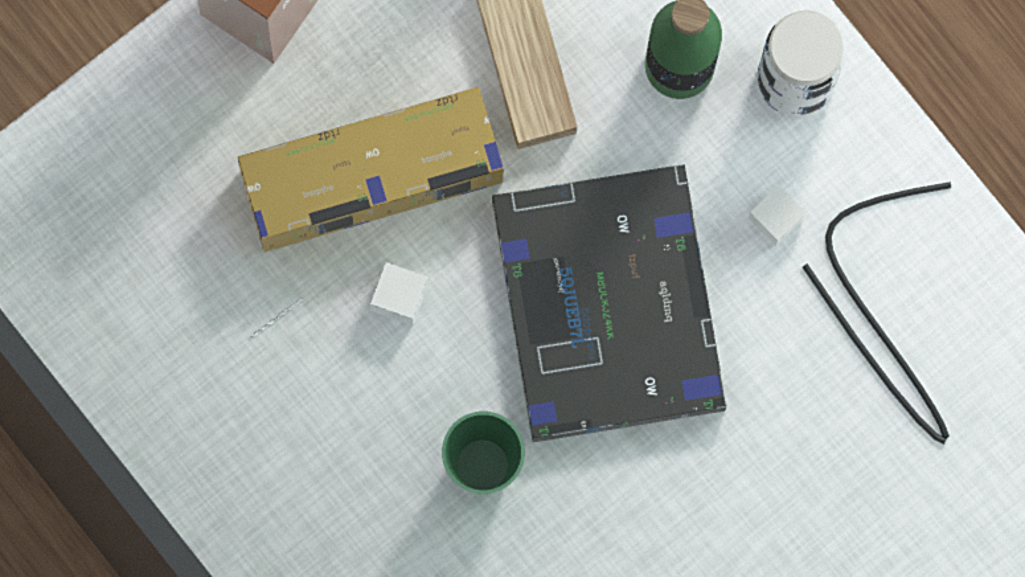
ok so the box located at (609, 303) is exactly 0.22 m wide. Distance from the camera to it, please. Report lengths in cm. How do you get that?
True size ≈ 22.0 cm (from the question)
Endpoints: (513, 319), (706, 286)
Size in the image = √((706 − 513)² + (319 − 286)²) = 196 px
Focal length ≈ 6190 px
Depth = focal length × true size ÷ size in the image = 6190 × 22.0 ÷ 196 = 694.8 cm
